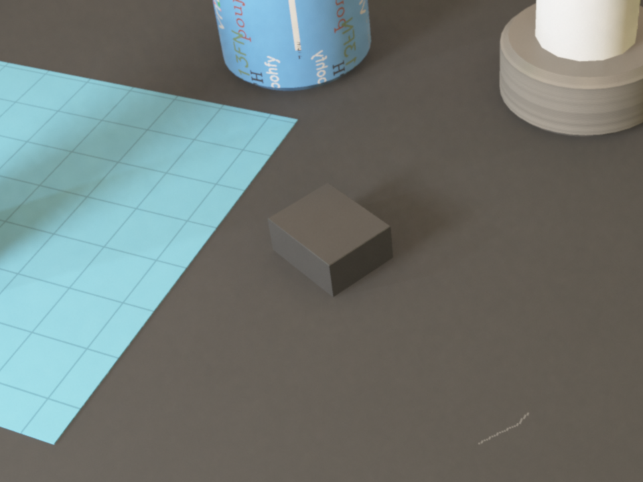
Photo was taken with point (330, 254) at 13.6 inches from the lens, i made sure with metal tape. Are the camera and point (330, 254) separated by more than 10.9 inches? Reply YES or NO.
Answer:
YES.
